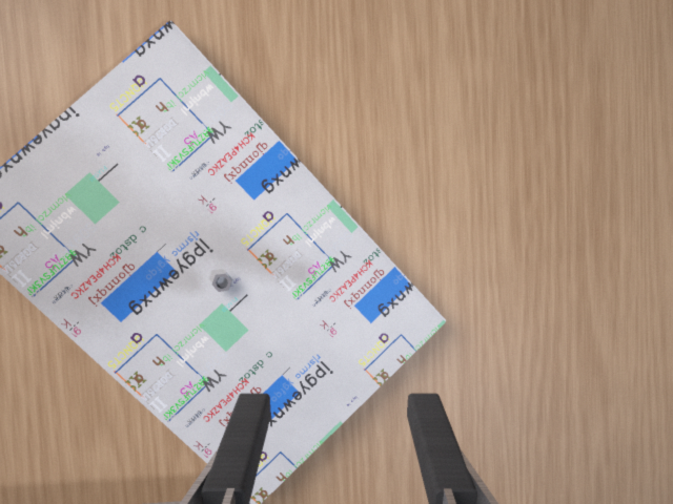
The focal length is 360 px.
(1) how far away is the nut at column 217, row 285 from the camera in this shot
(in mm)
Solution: 202 mm
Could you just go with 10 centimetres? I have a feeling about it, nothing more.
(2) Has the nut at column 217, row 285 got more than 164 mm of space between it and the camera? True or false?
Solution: true
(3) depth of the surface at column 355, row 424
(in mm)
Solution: 231 mm
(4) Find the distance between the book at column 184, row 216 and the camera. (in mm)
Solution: 201 mm
